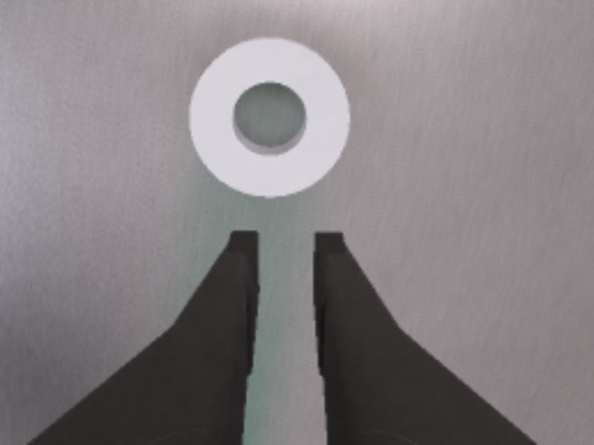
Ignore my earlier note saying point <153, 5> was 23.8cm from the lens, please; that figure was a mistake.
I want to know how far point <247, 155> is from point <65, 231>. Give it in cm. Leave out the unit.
10.1
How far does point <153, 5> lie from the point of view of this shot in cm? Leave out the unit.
29.8
